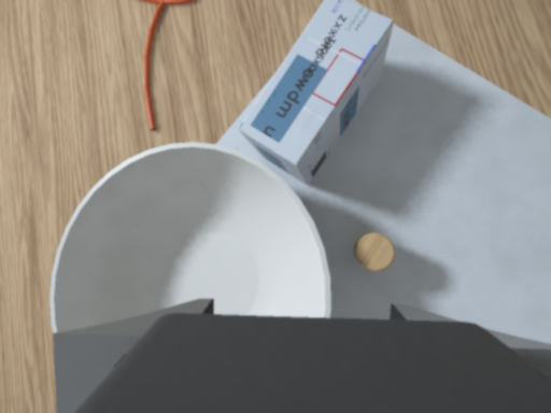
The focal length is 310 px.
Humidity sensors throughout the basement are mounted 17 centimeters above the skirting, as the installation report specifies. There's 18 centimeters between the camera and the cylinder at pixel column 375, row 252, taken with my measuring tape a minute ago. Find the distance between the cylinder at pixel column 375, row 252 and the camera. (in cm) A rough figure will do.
18 centimeters.

